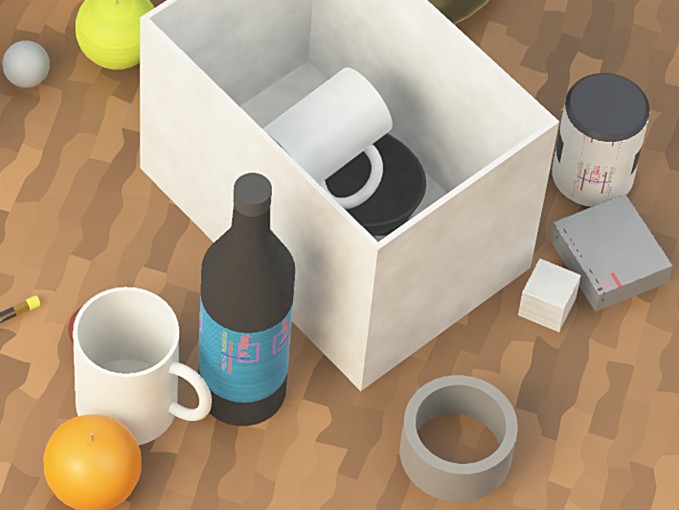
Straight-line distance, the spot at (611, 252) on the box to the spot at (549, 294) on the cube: 8 cm.
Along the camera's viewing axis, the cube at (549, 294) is 259 cm out.
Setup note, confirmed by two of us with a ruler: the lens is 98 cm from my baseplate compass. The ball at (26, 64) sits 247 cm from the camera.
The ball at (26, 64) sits 247 cm from the camera.
